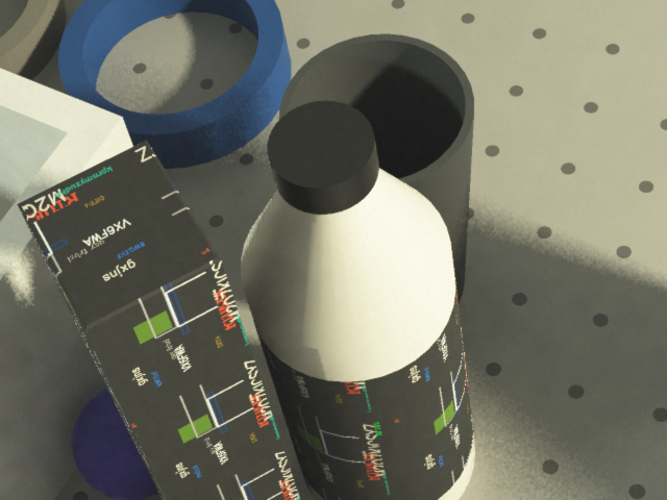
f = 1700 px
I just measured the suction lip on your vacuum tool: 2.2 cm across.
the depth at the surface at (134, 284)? Approximately 43.4 cm.
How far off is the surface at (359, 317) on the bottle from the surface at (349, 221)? Approximately 3.2 cm.
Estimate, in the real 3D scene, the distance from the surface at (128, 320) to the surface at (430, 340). Approximately 11.8 cm.
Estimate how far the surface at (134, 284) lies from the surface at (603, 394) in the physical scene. Approximately 25.6 cm.
